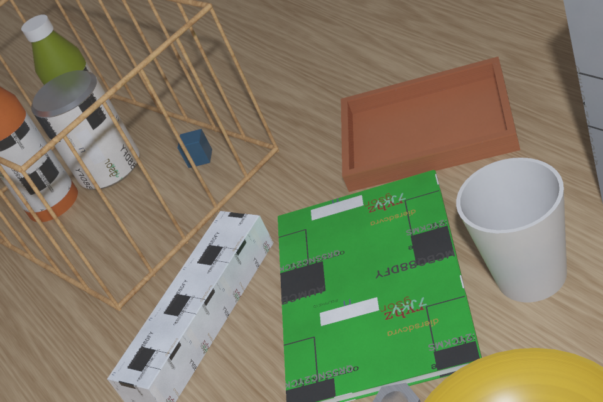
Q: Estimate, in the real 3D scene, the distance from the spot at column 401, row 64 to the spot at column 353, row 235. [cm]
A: Straight line: 25.6 cm.
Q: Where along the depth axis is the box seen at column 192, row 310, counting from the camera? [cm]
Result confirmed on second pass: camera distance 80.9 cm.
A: It's 80.9 cm, as stated.
